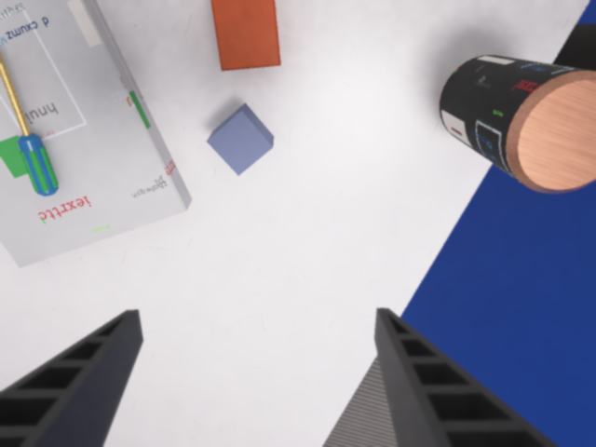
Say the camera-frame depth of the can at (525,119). About 9 in
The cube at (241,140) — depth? About 12.5 in
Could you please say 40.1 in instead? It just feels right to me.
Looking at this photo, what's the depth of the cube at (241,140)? About 12.5 in
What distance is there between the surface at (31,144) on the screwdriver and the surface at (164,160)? About 3.5 in
